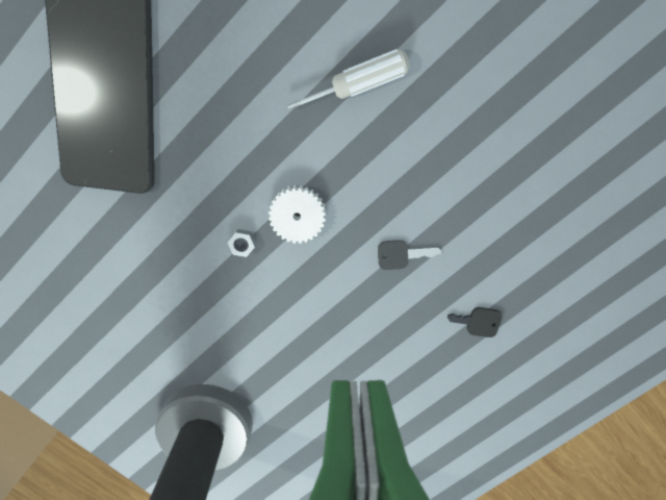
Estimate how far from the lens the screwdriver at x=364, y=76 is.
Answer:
31.1 cm
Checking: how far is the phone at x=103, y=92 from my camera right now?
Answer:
32.3 cm
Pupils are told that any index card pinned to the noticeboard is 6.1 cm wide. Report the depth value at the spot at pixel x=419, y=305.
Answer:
39.2 cm
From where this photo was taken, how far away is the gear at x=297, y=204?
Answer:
34.8 cm
